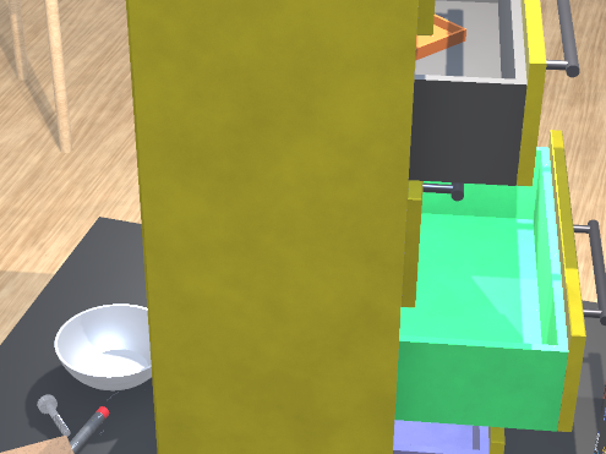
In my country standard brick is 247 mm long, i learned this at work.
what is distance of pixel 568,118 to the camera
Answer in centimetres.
323.5
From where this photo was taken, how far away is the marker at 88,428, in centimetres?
137.5
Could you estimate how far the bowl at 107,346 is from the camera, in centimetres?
149
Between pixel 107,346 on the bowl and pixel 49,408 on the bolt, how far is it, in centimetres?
11.6
